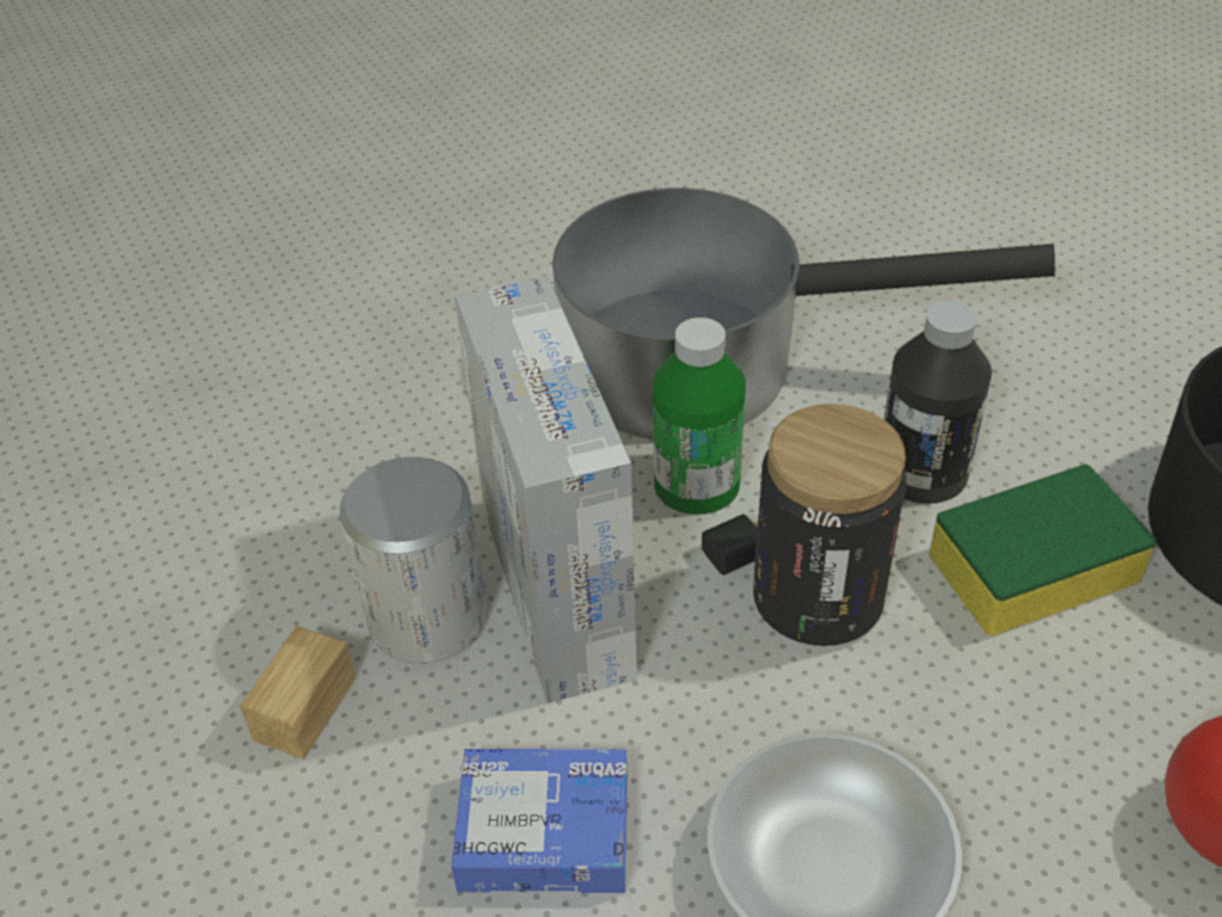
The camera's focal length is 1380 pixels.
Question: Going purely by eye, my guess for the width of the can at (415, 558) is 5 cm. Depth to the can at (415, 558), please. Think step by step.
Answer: True span ~ 7.1 cm
Opposite edges: (355, 574), (476, 544)
Apparent span = sqrt((476 - 355)**2 + (574 - 544)**2) = 125 px
Depth = focal length * true span / apparent span = 1380 * 7.1 / 125 = 78.4 cm
